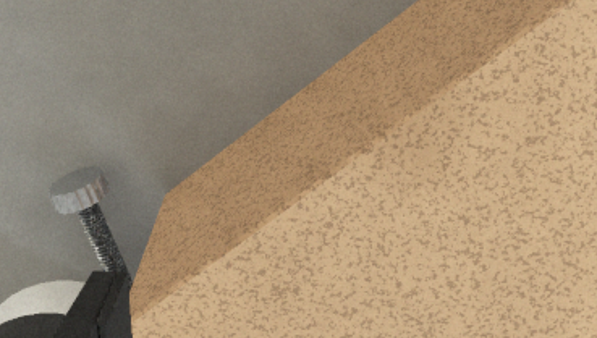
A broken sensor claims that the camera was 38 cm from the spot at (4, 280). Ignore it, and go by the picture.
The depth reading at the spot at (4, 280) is 25 cm.
